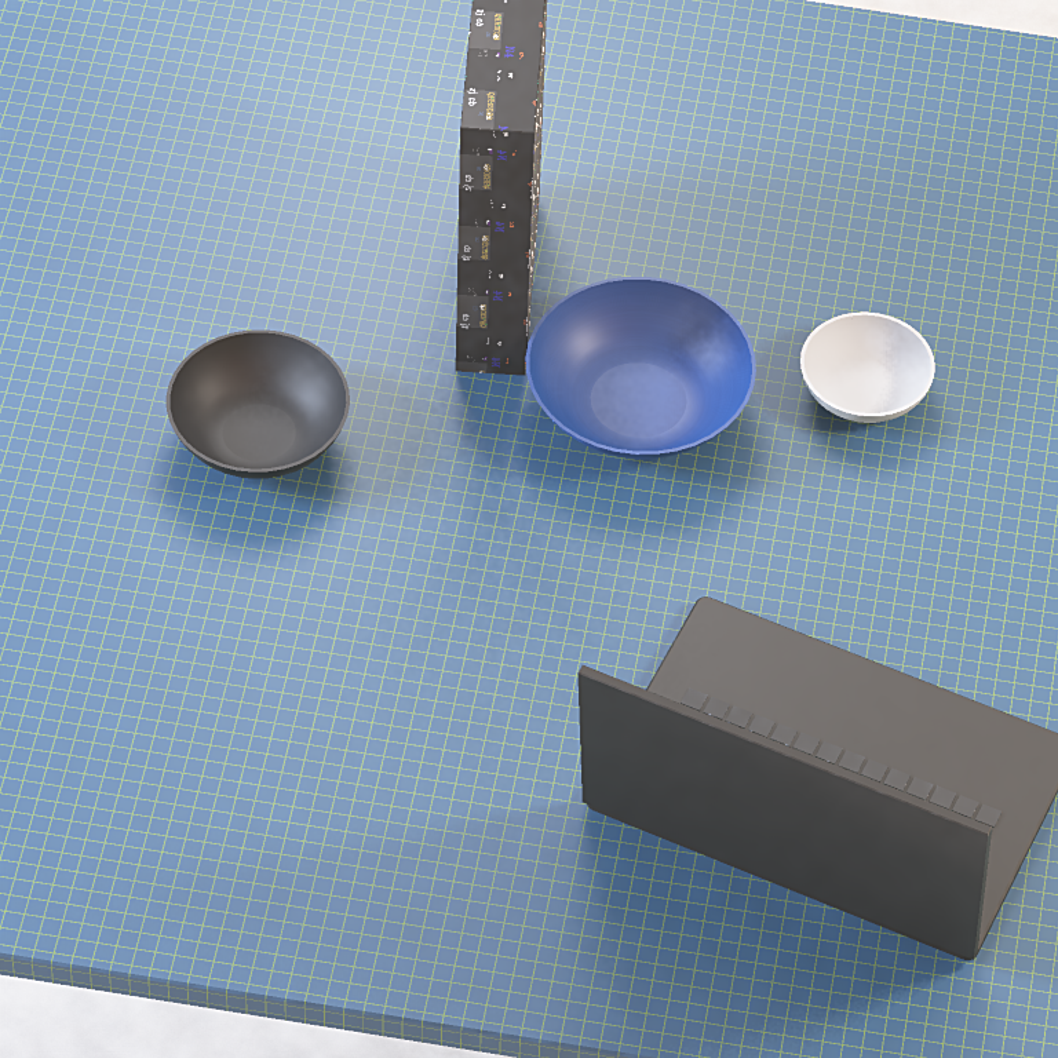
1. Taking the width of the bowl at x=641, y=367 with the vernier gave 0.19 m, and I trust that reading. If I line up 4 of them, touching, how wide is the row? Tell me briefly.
That comes to 0.76 m.
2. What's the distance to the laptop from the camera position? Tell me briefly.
Measured from the camera, the laptop is 3.65 m away.
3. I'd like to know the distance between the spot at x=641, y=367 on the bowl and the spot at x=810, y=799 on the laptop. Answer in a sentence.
The Euclidean distance from the spot at x=641, y=367 on the bowl to the spot at x=810, y=799 on the laptop measures 0.58 m.
